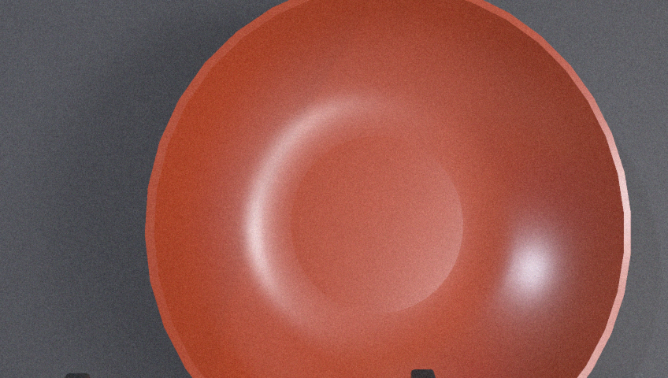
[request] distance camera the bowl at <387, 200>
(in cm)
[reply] 25.2 centimetres
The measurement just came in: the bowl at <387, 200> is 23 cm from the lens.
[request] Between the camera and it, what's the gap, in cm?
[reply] 23 centimetres
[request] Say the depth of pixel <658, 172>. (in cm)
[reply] 25.6 centimetres
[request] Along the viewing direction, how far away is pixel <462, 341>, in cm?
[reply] 22.4 centimetres
